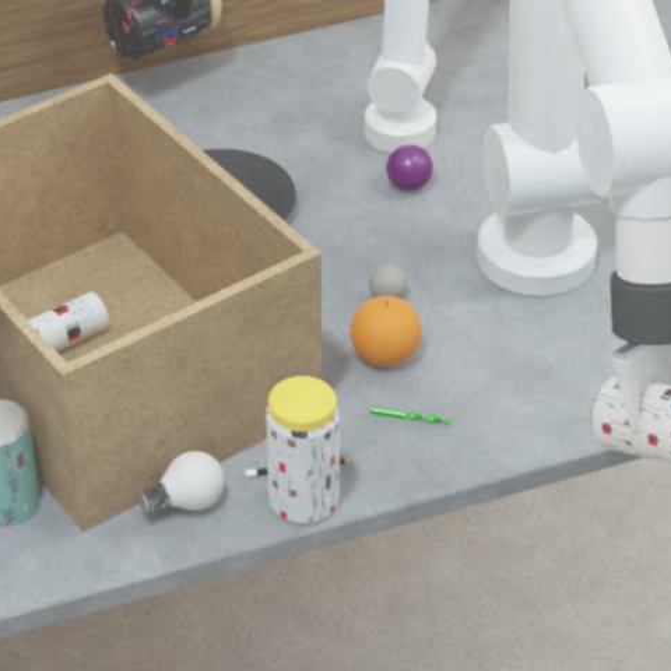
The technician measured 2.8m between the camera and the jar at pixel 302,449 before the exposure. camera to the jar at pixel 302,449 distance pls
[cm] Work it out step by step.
Distance = 280.0 cm (given)
Answer: 280.0 cm
